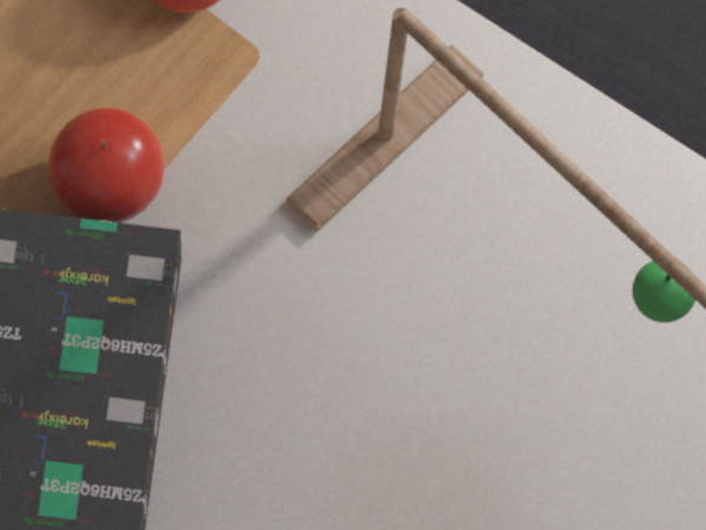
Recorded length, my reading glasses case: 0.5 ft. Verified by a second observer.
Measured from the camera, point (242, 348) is 7.1 ft away.
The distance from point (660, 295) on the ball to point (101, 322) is 1.2 ft.
